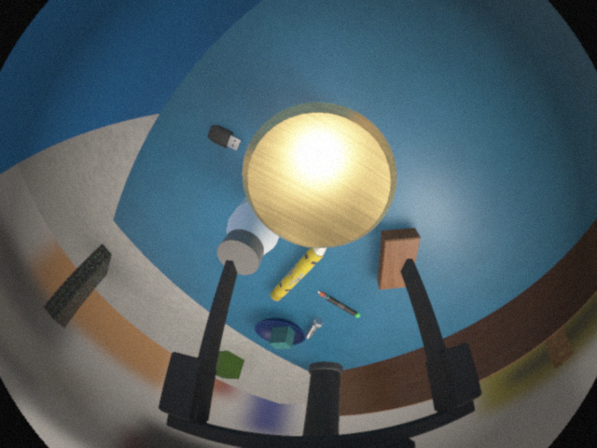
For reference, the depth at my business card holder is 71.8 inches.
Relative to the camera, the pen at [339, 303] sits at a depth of 11.4 inches.
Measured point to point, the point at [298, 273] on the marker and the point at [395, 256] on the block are 4.7 inches apart.
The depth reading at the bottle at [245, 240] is 5 inches.
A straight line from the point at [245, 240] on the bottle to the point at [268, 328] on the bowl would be 11.8 inches long.
